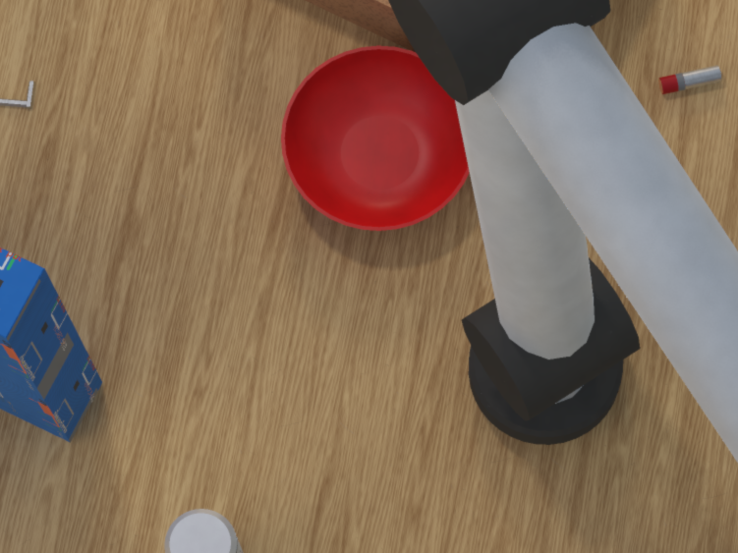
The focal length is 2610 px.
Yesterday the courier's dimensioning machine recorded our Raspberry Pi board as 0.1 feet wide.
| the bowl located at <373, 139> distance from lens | 7 feet. |
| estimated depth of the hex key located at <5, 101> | 7 feet. |
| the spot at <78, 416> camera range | 6.7 feet. |
